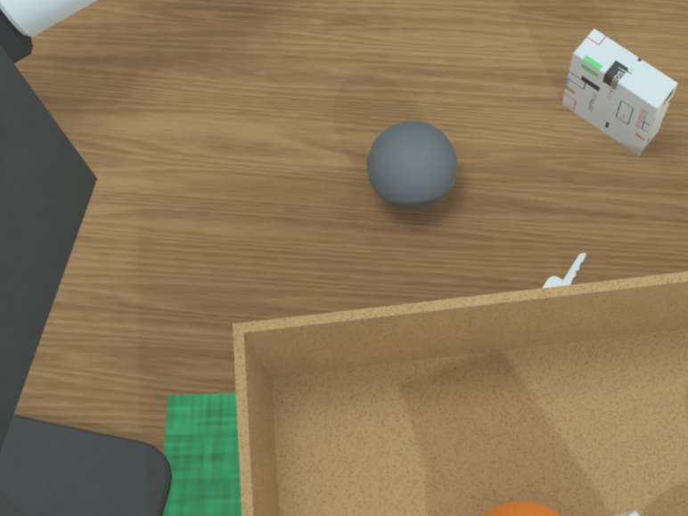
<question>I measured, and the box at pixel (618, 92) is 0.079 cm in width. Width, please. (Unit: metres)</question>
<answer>Roughly 0.079m. The 0.079 cm figure must have the wrong number or unit.</answer>
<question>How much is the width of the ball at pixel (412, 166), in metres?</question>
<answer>0.065m</answer>
